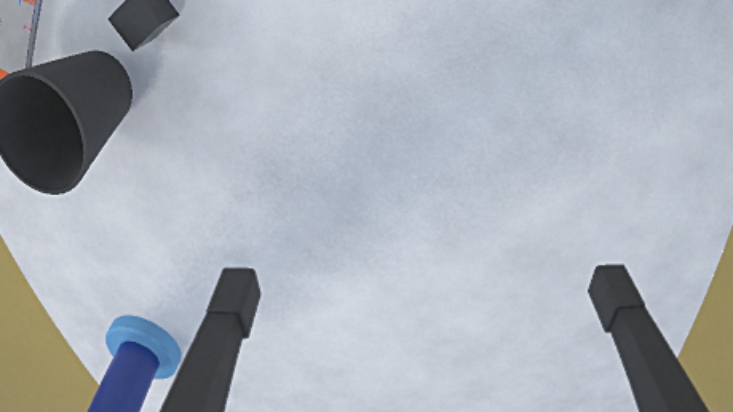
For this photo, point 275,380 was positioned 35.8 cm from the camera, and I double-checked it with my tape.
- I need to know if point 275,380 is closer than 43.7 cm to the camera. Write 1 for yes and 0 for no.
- 1
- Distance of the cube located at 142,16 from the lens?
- 18.8 cm.
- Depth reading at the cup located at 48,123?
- The camera is 21.6 cm from the cup located at 48,123.
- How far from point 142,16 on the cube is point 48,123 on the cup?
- 8.6 cm
